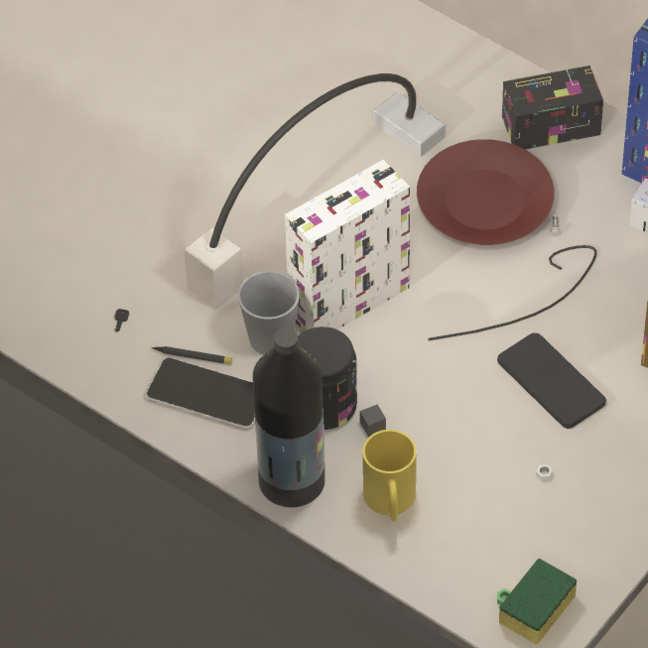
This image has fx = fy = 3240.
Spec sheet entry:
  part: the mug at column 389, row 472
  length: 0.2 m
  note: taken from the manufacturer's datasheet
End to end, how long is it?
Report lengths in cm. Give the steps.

Real size = 20.0 cm, as given
There's nothing to calculate: the length is 20.0 cm.
